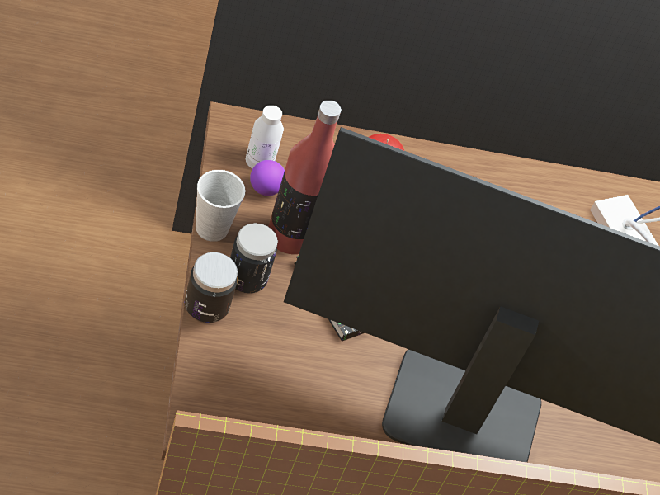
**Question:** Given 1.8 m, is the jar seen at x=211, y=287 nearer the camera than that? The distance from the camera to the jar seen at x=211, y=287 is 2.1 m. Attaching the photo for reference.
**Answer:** no

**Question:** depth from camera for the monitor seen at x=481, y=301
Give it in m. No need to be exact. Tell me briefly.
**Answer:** 2 m from the camera.

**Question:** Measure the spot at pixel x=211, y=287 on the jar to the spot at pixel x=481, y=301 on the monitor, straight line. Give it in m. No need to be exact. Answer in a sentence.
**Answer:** I get 0.4 m.

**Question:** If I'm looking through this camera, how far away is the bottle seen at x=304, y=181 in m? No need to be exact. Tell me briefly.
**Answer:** Depth: 2.1 m.

